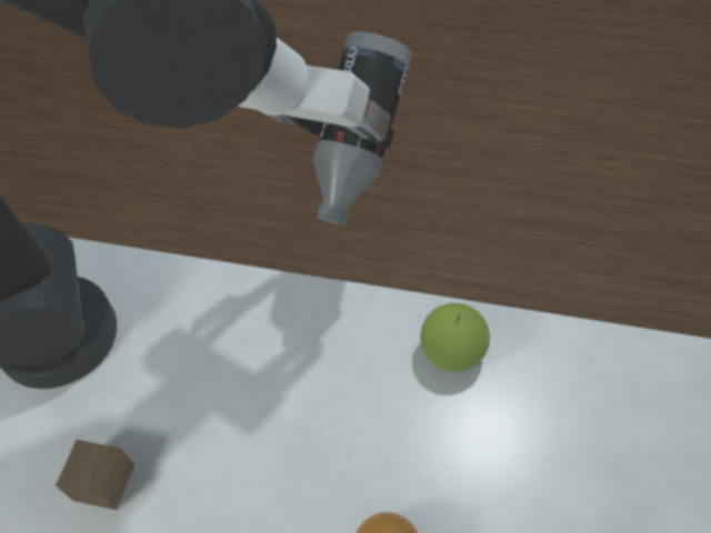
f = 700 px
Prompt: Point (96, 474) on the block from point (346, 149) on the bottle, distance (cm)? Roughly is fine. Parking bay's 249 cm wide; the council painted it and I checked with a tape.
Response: Estimated: 39 cm.

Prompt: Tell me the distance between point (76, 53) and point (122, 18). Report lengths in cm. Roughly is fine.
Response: roughly 196 cm

